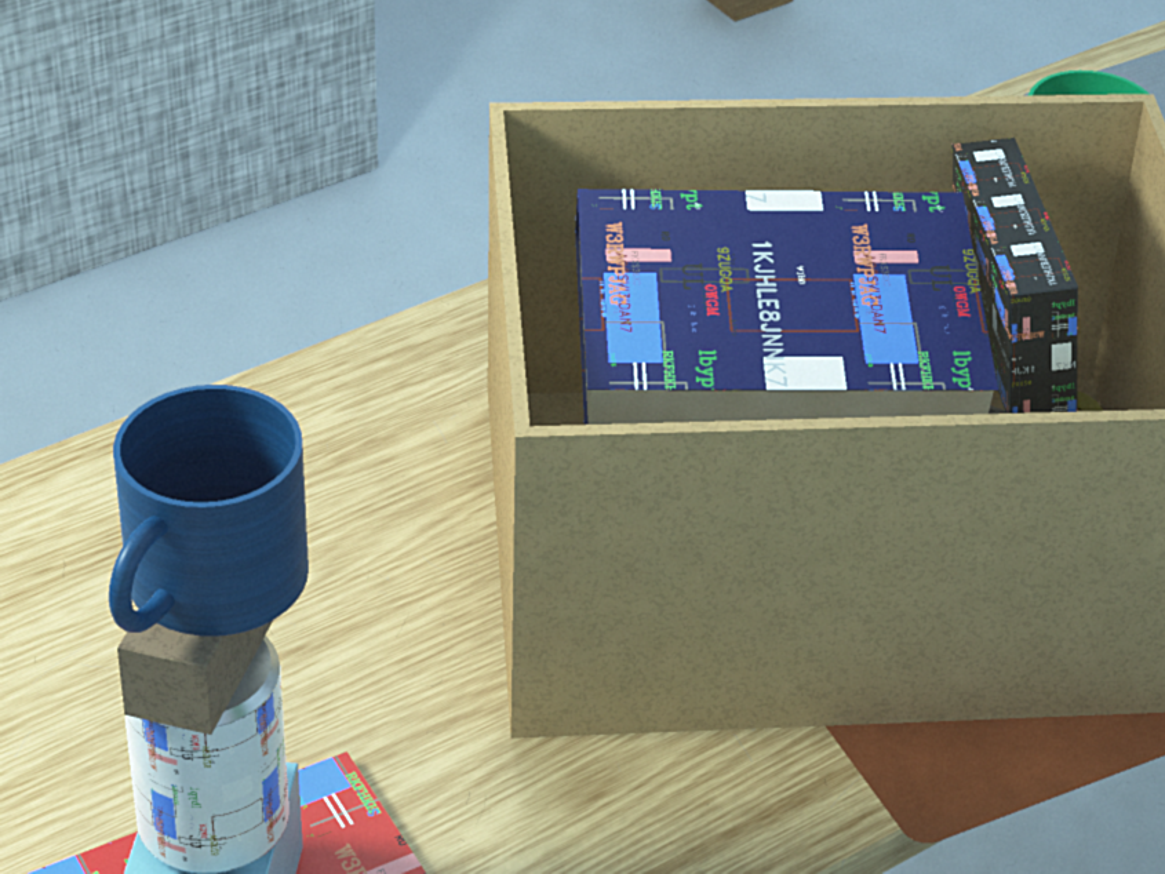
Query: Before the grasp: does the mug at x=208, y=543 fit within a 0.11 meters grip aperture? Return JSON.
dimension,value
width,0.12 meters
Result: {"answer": false}
